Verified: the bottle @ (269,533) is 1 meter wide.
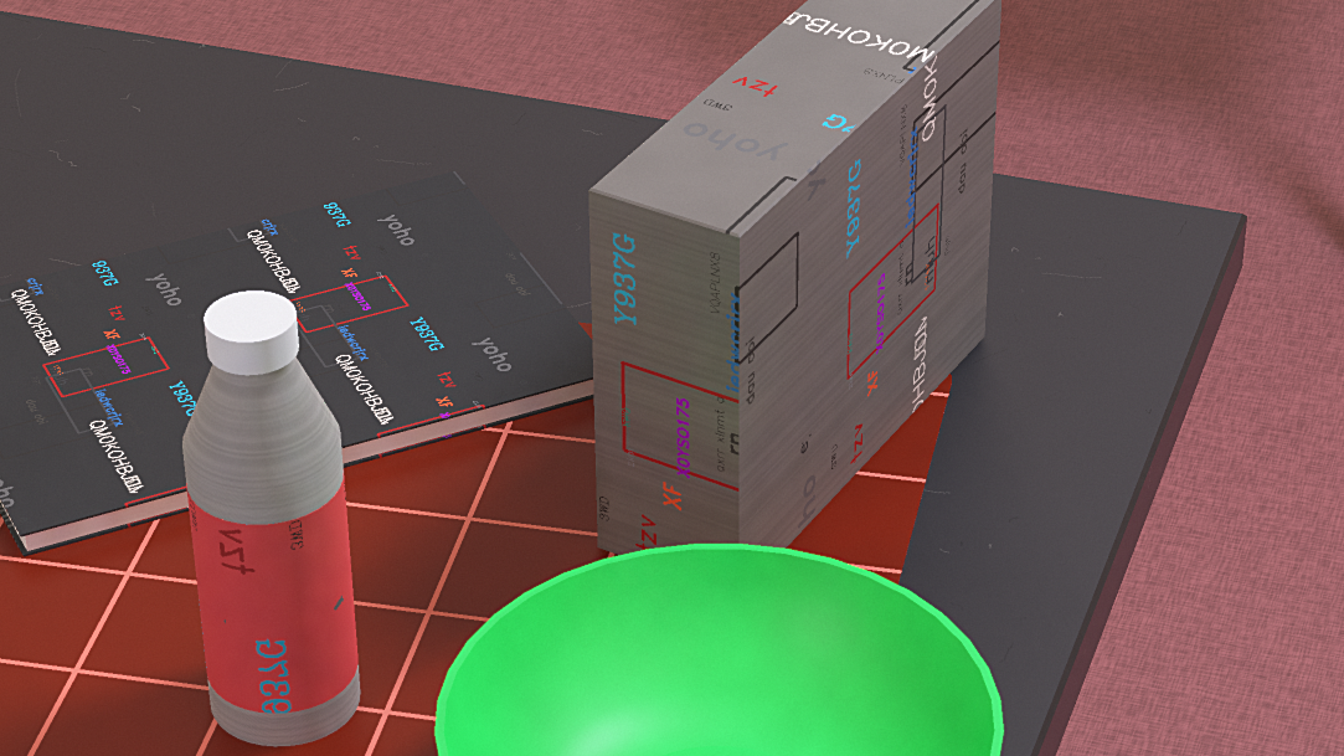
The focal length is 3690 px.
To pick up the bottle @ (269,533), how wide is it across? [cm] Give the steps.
1 meter can't be right, so I'll go by the picture.
Distance ≈ 123.8 cm
Endpoints: (191, 524), (346, 511)
Size in pixels = sqrt((346 - 191)^2 + (524 - 511)^2) = 156 px
Physical size = distance * size in pixels / focal length = 123.8 * 156 / 3690 = 5.2 cm
